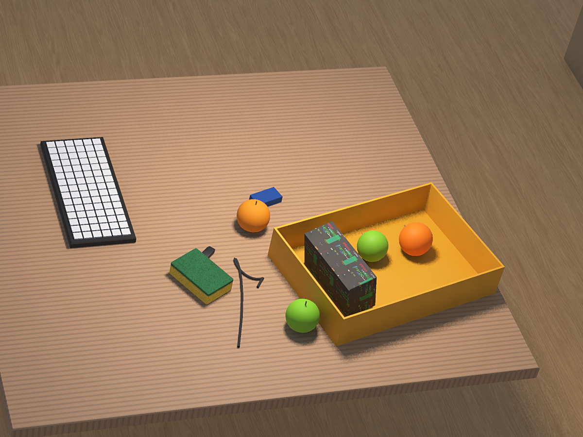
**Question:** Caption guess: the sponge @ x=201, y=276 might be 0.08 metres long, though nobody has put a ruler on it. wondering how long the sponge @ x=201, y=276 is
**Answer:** about 0.11 metres

